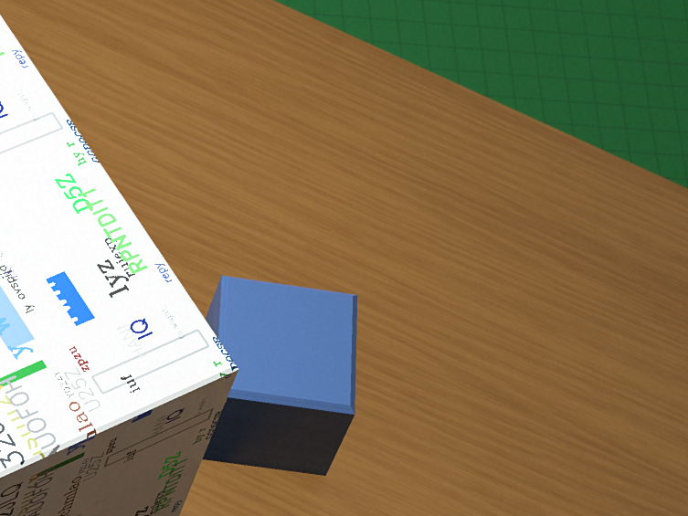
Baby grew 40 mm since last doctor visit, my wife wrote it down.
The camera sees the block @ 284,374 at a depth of 700 mm.
